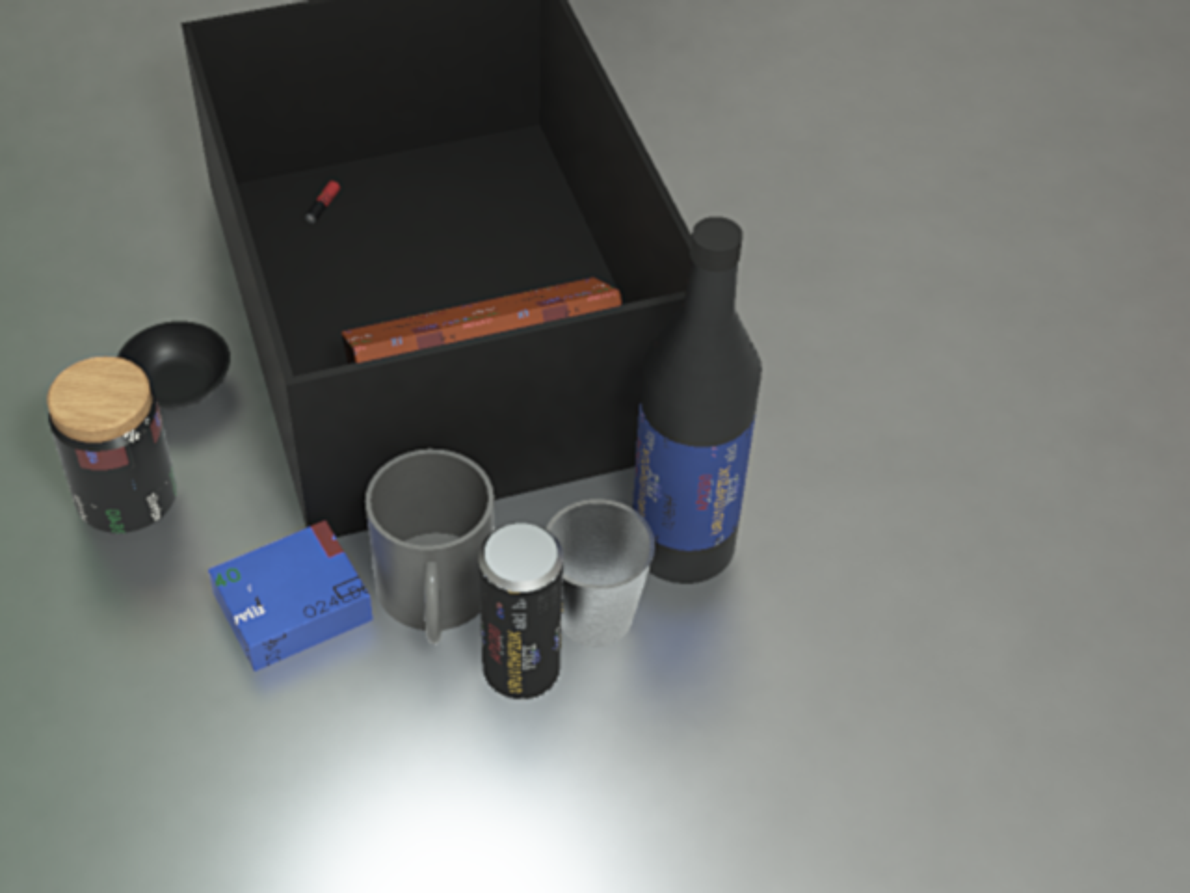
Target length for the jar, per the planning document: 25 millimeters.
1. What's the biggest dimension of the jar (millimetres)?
128 millimeters.
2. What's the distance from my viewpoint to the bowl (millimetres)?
1374 millimeters.
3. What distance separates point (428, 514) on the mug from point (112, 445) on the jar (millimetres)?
223 millimeters.
